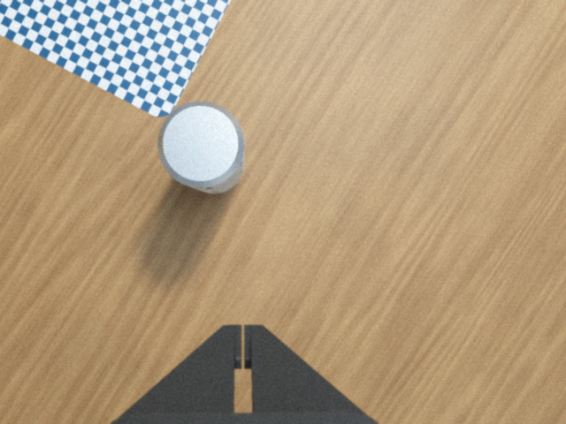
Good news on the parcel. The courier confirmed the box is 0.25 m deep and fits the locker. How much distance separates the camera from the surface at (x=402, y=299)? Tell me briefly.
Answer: About 0.435 m from the camera.
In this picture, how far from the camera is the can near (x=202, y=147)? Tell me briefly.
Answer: Estimated at 0.287 m.
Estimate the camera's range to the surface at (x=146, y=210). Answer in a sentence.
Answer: I'd say 0.416 m.
